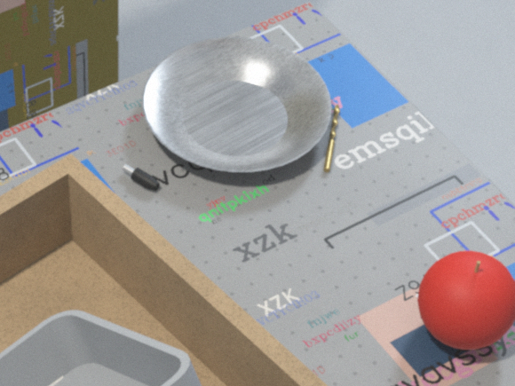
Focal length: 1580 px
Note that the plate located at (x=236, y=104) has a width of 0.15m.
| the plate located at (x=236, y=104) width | 0.15m |
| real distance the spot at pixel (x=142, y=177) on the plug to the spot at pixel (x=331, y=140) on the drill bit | 0.16m |
